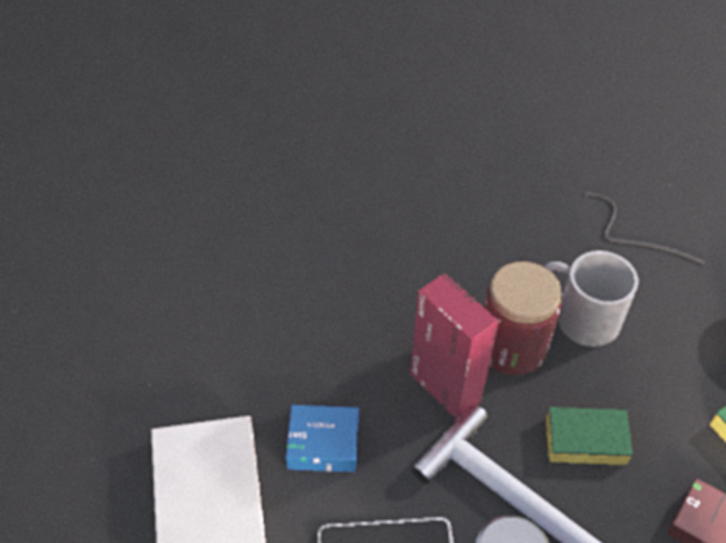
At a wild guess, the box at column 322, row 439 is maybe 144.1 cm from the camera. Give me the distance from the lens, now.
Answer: That's 112.9 cm.
